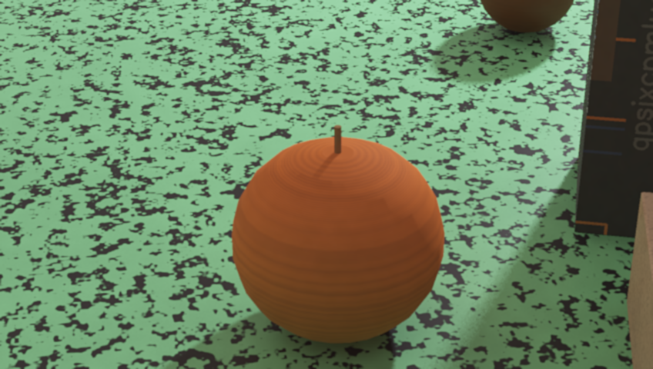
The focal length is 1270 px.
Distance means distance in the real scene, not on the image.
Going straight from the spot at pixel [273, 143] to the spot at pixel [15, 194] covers 124 mm.
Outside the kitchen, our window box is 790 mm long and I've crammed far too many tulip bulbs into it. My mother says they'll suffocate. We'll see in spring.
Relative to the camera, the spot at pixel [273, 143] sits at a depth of 611 mm.
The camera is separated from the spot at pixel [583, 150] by 517 mm.
